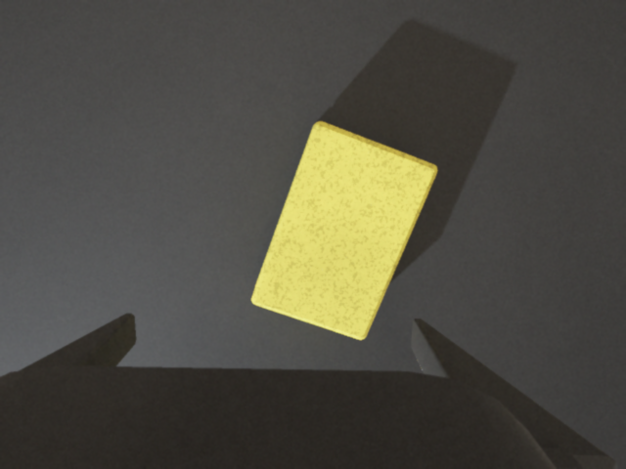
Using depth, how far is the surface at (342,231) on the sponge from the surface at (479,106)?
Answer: 0.094 meters
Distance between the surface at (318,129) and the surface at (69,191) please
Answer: 0.131 meters
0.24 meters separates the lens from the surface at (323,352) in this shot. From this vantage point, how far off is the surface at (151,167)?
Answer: 0.215 meters
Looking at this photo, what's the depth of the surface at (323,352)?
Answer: 0.24 meters
